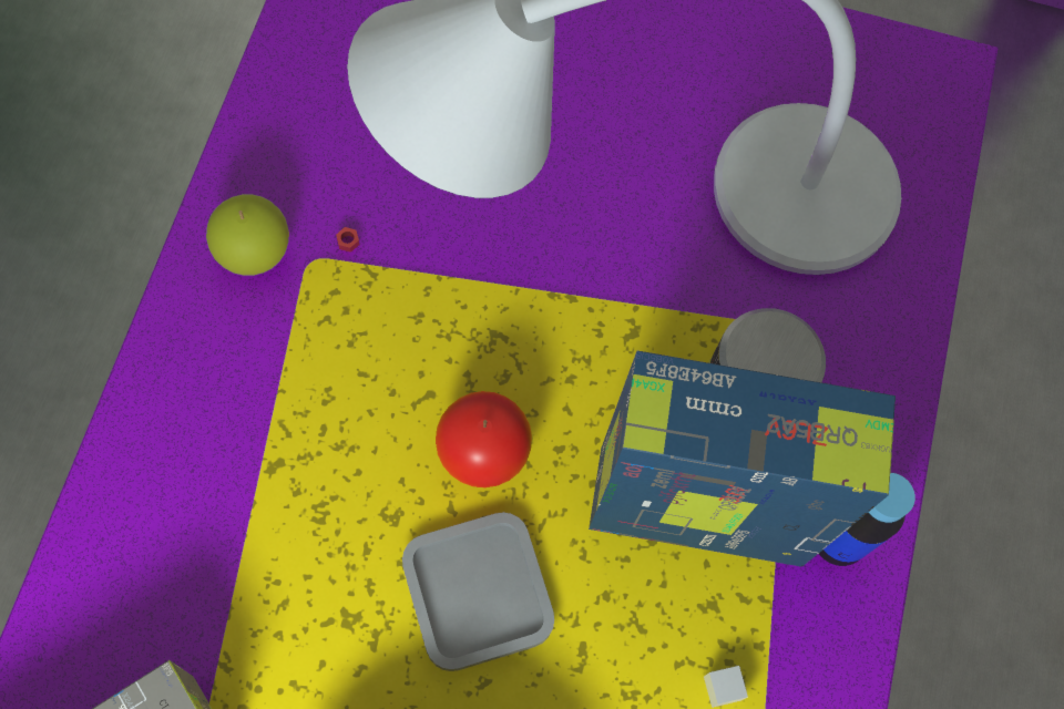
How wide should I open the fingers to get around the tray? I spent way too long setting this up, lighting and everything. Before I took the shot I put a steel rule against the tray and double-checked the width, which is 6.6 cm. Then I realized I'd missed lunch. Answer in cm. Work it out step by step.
Real span ≈ 6.6 cm (as stated)
No estimate is needed, so the answer is 6.6 cm.
